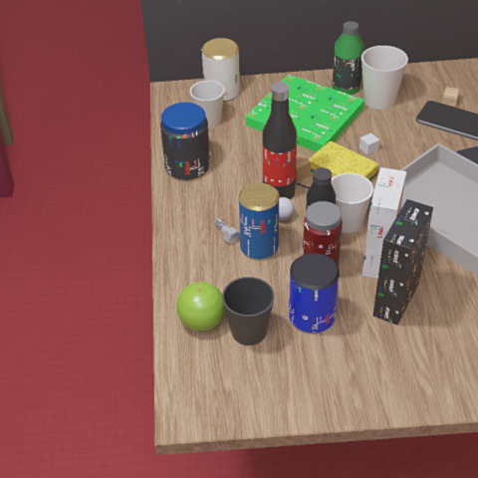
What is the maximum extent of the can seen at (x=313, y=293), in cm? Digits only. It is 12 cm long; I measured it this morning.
12

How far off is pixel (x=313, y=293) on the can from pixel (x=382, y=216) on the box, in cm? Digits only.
16

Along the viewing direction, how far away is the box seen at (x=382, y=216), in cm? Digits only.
126

